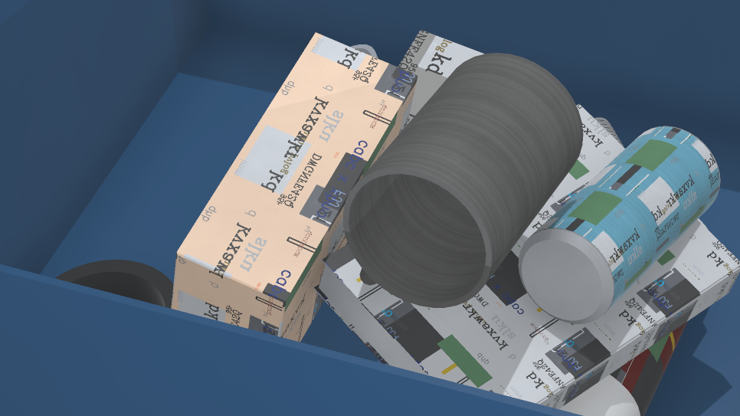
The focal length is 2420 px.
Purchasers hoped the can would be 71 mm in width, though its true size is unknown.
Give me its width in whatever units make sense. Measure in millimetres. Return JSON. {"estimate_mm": 51}
